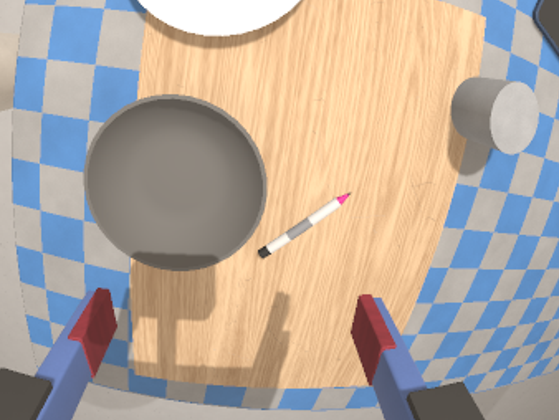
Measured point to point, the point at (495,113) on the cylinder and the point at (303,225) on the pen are 171 mm apart.
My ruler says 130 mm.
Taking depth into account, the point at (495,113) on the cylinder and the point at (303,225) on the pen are 130 mm apart.
